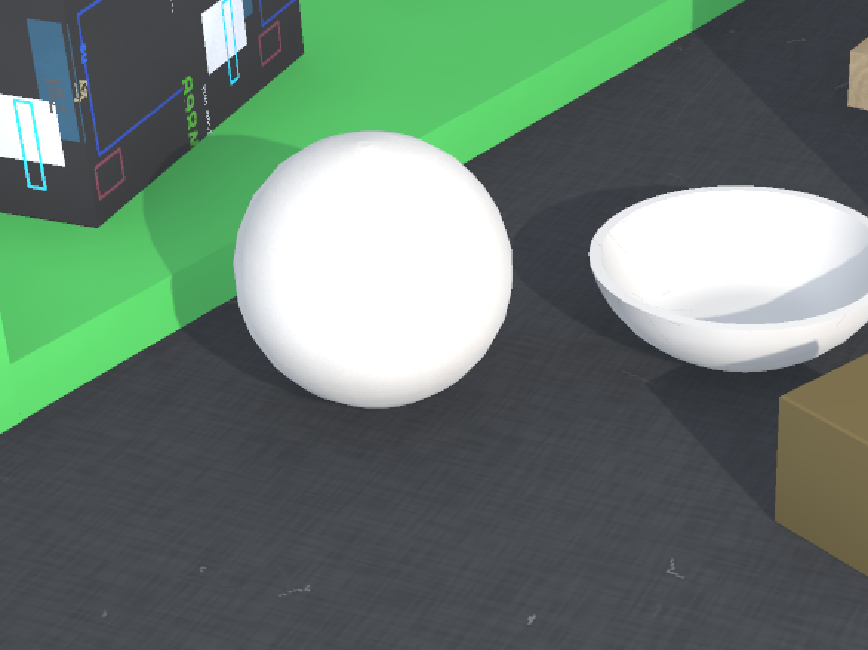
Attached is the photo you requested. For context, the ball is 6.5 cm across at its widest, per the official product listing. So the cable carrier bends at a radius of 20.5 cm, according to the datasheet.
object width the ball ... 6.5 cm.
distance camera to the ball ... 48.6 cm.
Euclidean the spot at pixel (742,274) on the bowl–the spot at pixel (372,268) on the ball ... 12.7 cm.
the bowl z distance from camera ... 57.9 cm.
